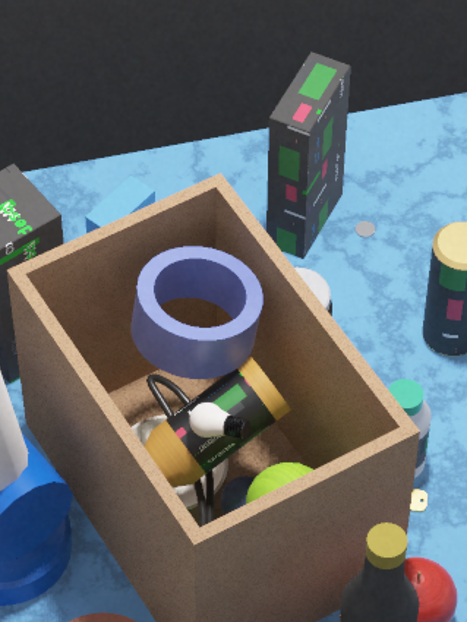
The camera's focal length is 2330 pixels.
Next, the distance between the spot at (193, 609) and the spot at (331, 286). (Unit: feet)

1.5 ft

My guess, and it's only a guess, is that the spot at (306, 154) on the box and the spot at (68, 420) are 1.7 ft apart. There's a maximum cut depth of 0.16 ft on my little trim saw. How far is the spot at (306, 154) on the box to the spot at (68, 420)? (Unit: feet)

1.1 ft

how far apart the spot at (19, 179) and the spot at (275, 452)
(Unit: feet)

1.1 ft

